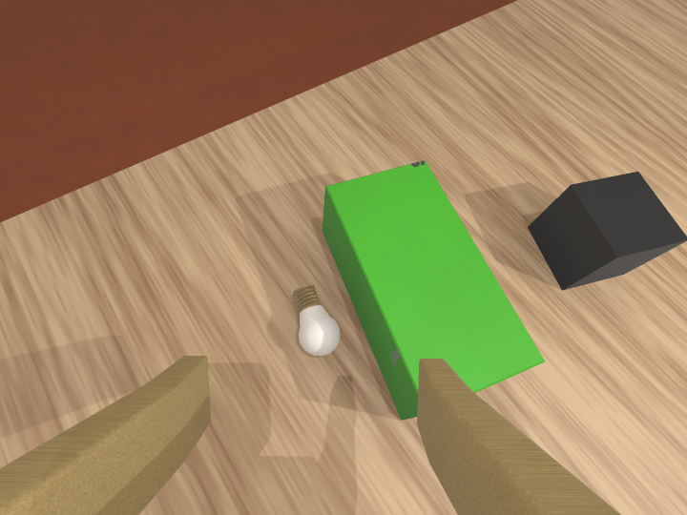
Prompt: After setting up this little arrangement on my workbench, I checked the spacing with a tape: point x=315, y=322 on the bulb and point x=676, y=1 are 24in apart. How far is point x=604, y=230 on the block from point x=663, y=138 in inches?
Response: 8.2

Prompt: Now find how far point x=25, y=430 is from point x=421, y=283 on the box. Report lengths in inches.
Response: 9.2

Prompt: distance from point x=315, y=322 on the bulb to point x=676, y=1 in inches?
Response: 24

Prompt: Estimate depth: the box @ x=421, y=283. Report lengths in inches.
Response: 8.1

